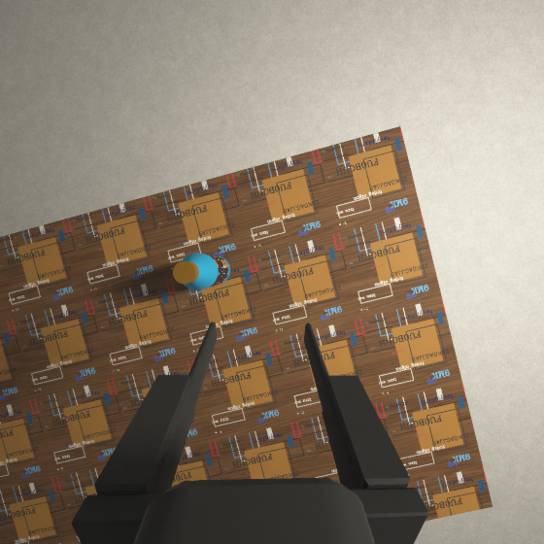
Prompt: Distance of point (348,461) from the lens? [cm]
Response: Approximately 7.3 centimeters.

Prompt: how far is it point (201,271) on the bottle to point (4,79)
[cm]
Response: Approximately 168.4 centimeters.

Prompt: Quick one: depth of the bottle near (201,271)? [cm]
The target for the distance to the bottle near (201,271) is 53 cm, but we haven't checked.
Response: Approximately 30.5 centimeters.

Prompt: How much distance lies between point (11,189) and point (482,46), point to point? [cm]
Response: Approximately 230.9 centimeters.

